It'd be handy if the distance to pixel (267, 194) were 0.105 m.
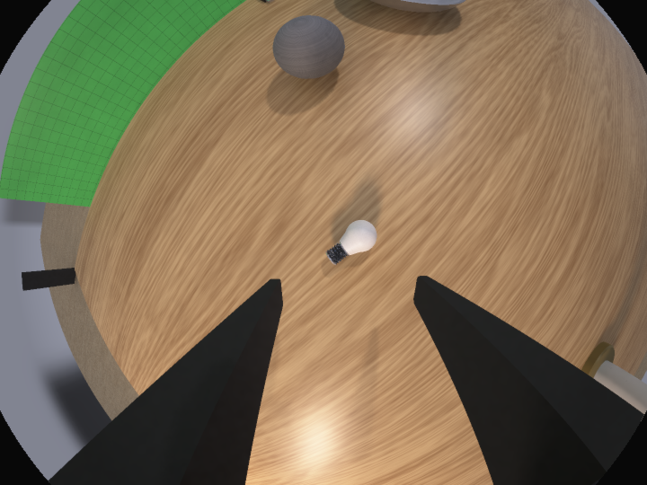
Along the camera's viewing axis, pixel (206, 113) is 0.211 m out.
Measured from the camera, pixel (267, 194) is 0.197 m away.
